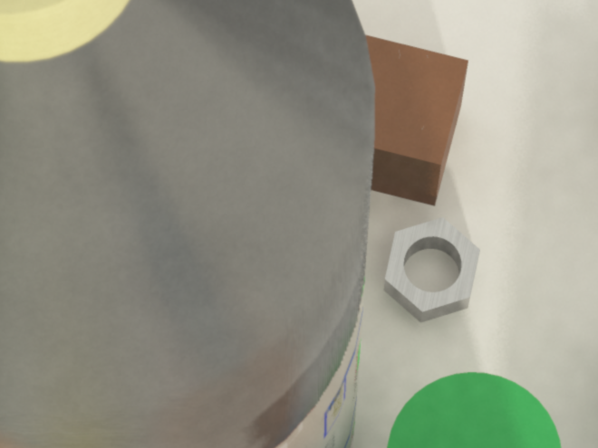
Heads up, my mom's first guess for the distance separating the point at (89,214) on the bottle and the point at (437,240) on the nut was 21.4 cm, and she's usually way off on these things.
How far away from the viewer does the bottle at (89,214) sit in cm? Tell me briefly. Approximately 36 cm.
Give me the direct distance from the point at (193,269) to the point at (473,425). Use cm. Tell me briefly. Estimated: 17.3 cm.
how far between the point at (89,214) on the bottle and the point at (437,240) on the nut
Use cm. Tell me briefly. Close to 27.4 cm.
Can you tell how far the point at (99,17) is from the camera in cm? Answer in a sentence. The depth is 33.2 cm.
